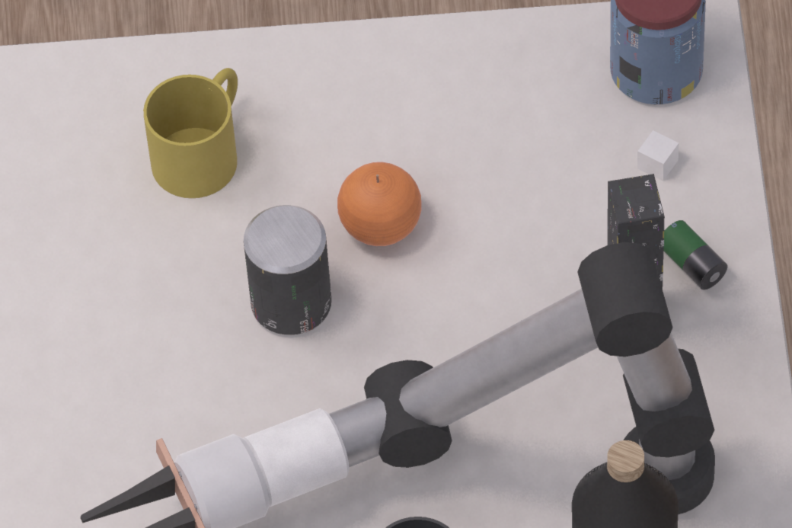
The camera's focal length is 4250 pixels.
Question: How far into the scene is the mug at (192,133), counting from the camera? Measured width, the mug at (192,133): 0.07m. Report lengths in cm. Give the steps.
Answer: True size = 7.0 cm (given)
Endpoints: (148, 142), (233, 129)
Size in the image = sqrt((233 - 148)^2 + (142 - 129)^2) = 86 px
Distance = focal length * true size / size in the image = 4250 * 7.0 / 86 = 345.9 cm
